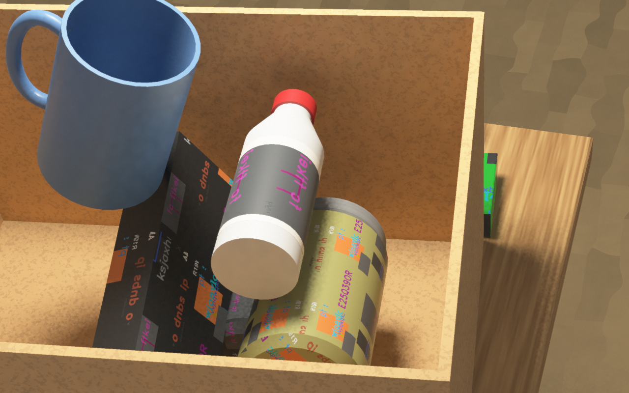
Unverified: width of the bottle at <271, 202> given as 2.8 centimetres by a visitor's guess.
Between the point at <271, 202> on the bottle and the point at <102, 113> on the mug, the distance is 11.3 centimetres.
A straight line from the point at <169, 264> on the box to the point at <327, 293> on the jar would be 11 centimetres long.
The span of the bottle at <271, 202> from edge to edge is 5.2 centimetres.
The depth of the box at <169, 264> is 82.2 centimetres.
